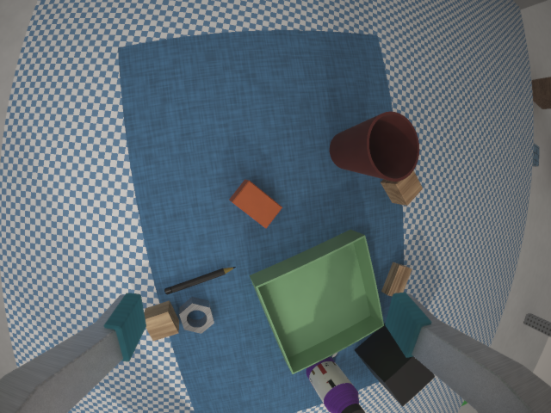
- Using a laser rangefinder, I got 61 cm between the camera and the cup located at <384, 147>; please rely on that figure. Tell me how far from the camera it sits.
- 61 cm.
